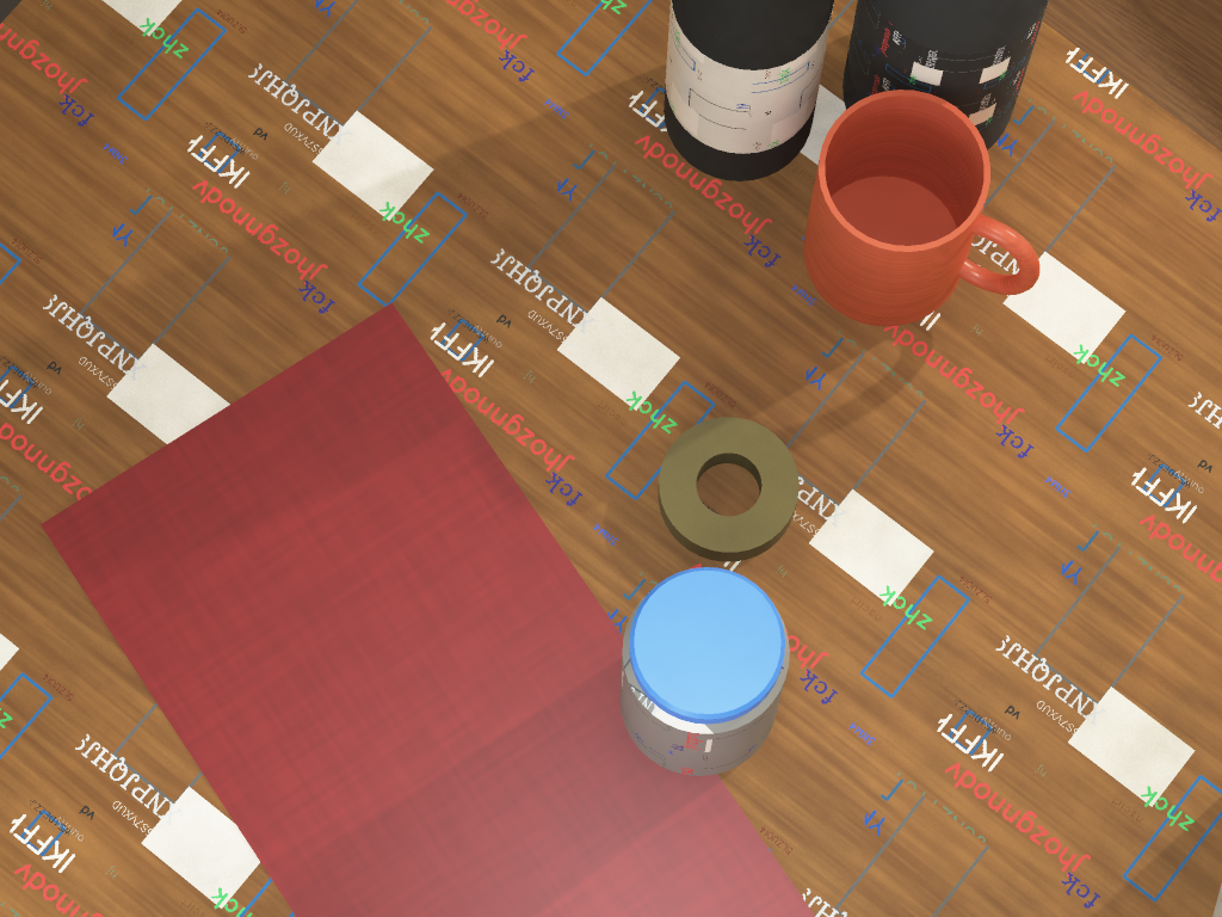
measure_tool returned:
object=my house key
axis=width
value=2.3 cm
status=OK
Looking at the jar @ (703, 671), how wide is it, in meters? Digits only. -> 0.07
